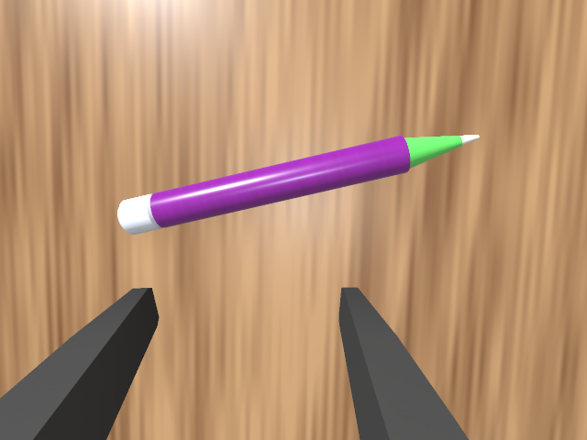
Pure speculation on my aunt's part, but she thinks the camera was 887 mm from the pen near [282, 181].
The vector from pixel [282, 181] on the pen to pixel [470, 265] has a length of 55 mm.
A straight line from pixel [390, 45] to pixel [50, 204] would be 101 mm long.
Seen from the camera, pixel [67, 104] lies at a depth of 82 mm.
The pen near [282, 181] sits 72 mm from the camera.
